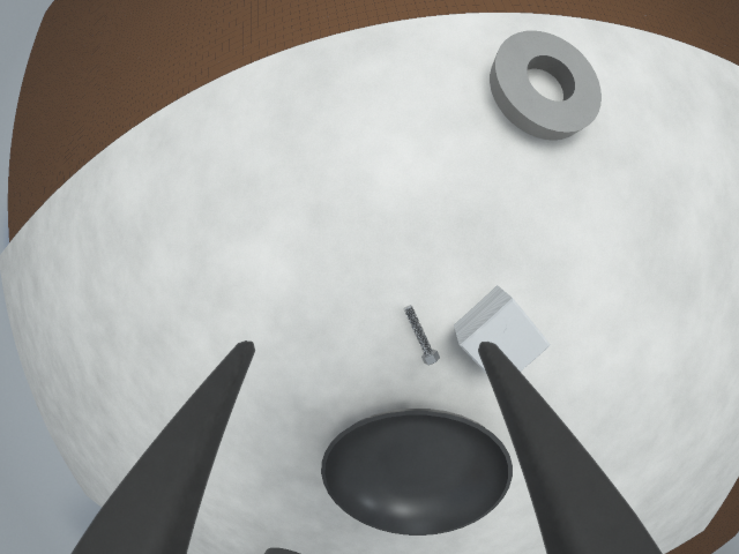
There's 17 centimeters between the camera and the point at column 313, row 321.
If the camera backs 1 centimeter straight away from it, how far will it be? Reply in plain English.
That would be 18 centimeters.
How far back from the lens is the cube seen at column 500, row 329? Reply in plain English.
12.2 centimeters.
